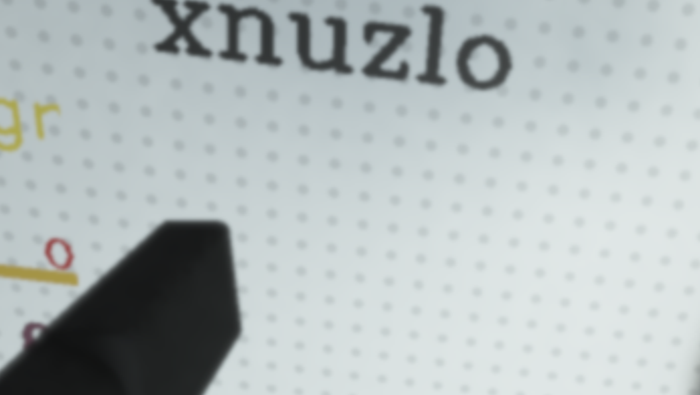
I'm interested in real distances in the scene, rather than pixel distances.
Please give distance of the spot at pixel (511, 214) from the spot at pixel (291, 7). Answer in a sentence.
From the spot at pixel (511, 214) to the spot at pixel (291, 7) it is 88 mm.
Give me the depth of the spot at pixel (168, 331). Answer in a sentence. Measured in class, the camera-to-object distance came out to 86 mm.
The distance between the lens and the spot at pixel (168, 331) is 86 mm.
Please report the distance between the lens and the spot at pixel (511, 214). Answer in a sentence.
The camera is separated from the spot at pixel (511, 214) by 210 mm.
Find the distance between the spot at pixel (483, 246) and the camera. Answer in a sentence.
The depth of the spot at pixel (483, 246) is 216 mm.
